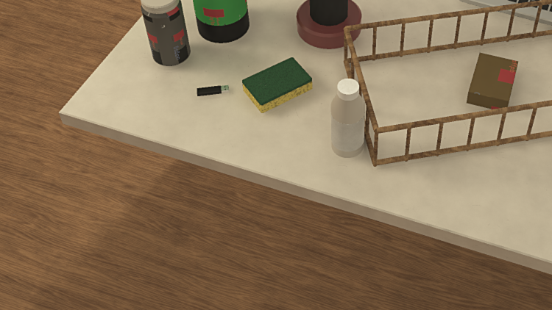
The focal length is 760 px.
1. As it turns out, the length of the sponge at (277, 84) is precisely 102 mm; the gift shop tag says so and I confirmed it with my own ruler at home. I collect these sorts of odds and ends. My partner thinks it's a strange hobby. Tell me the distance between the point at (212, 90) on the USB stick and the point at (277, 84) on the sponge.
Approximately 108 mm.
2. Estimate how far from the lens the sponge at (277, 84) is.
Approximately 1217 mm.
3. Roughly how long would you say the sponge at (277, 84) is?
102 mm.
